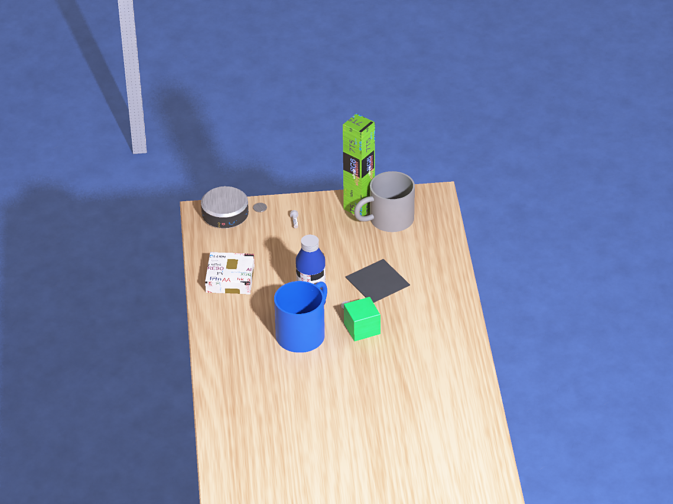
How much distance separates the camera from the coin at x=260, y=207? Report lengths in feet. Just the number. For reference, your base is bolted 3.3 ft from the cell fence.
12.4
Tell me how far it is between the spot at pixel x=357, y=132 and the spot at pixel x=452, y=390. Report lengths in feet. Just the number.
1.7
